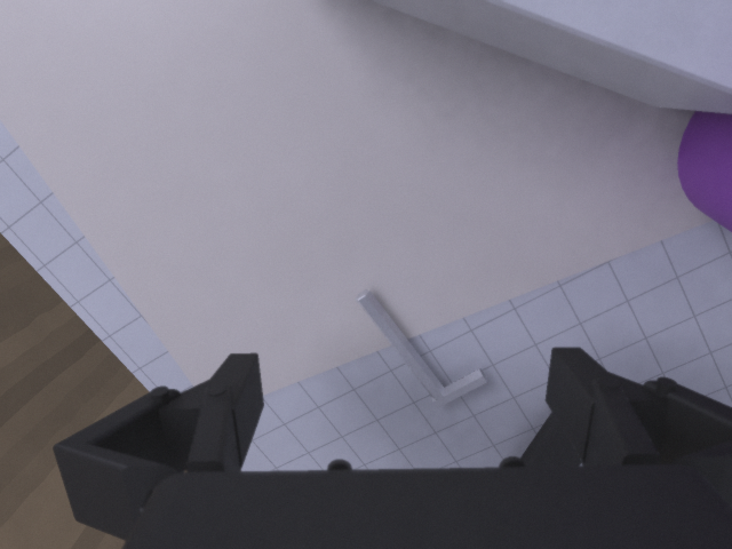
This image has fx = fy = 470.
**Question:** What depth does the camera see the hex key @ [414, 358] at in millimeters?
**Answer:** 189 mm

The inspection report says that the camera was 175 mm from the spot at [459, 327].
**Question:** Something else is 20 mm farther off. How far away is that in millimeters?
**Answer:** 195 mm

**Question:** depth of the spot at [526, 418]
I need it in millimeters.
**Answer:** 188 mm

